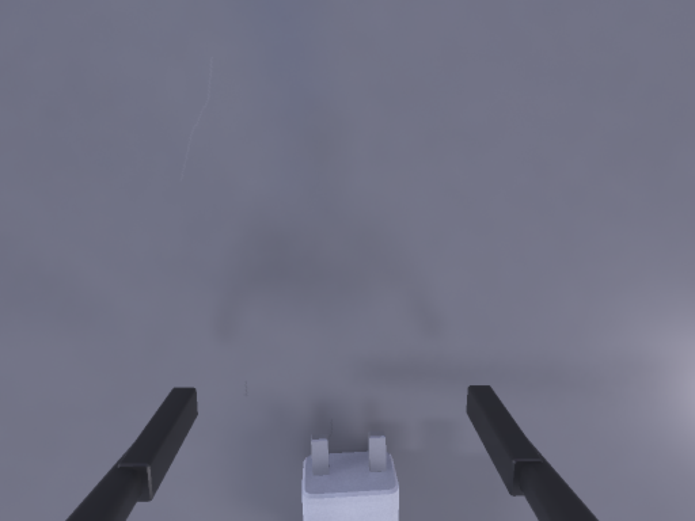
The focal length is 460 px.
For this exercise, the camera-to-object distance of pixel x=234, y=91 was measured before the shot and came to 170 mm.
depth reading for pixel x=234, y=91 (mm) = 170
